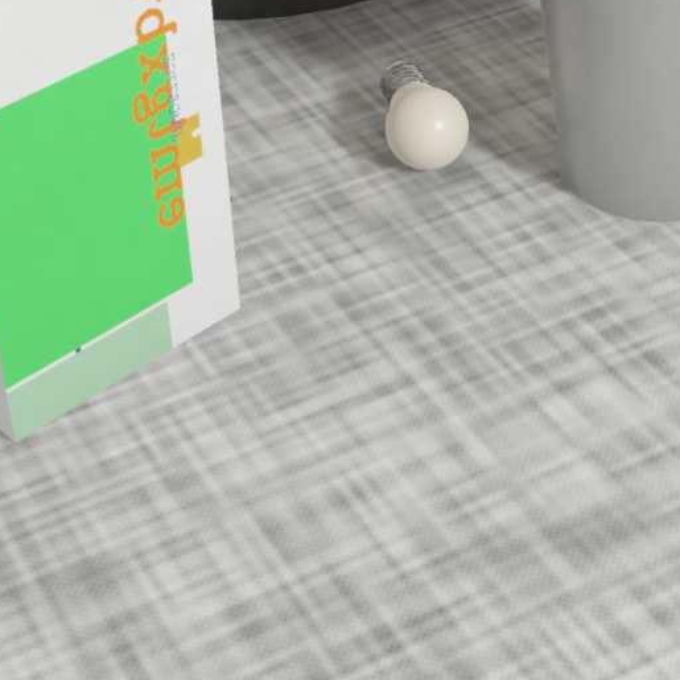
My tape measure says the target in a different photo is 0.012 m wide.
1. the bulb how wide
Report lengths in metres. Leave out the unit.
0.022
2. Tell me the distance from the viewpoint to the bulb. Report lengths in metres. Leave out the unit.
0.545
